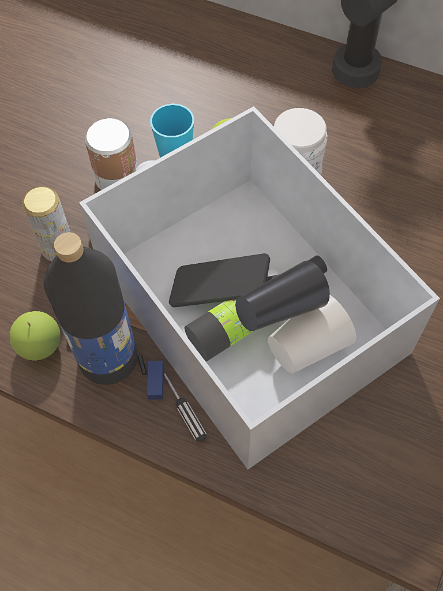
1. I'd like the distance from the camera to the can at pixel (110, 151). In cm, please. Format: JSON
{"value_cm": 115.4}
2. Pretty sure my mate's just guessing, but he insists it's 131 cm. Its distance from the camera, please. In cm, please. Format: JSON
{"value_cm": 115.4}
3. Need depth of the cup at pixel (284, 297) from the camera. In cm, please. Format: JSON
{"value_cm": 98.1}
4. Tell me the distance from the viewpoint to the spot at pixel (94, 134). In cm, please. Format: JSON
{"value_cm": 117}
